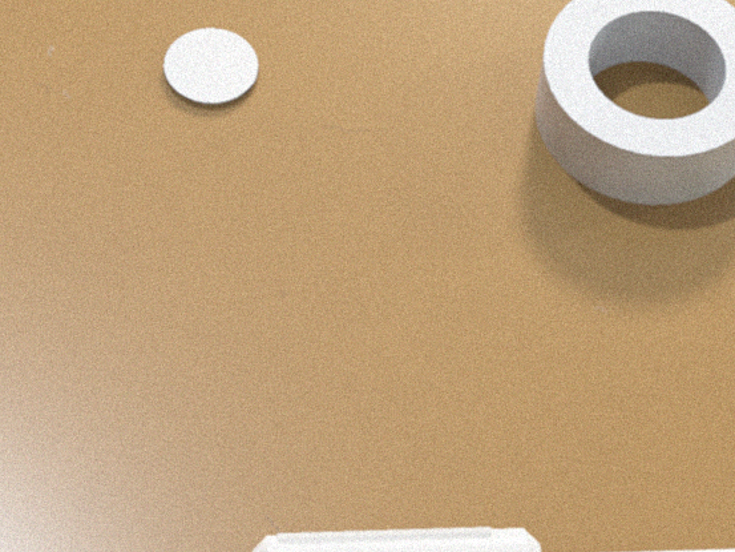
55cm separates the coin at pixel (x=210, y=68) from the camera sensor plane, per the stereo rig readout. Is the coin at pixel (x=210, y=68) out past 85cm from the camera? No
